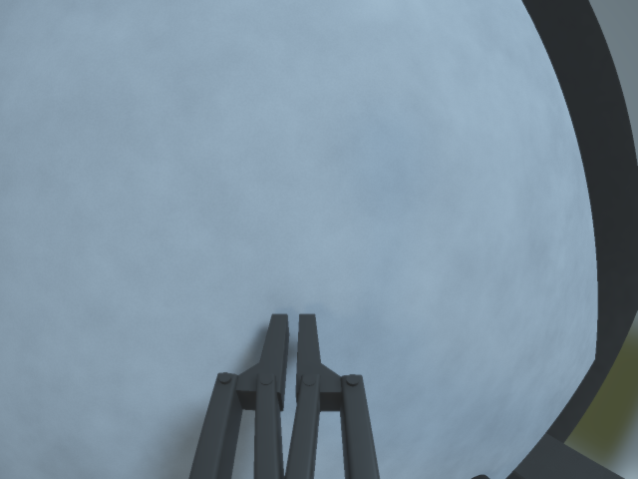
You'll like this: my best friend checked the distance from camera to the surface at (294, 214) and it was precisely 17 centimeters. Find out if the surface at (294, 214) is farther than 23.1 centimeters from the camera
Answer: no
